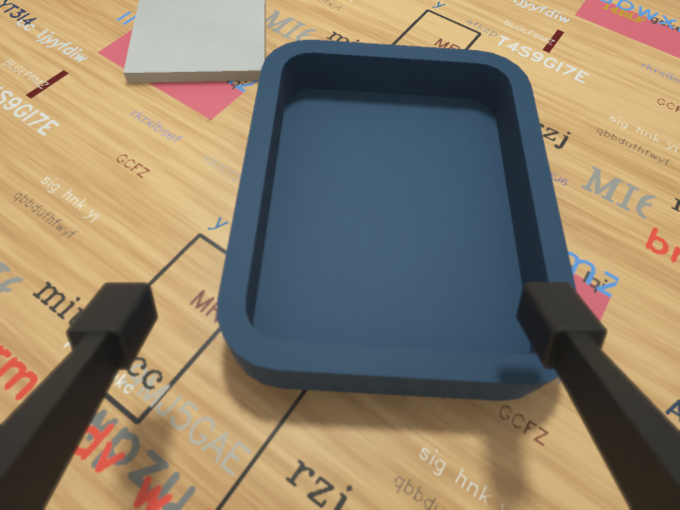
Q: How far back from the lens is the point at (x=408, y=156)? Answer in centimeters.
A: 17.9
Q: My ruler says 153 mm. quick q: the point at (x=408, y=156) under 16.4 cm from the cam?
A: yes
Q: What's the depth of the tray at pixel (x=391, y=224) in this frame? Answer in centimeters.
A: 14
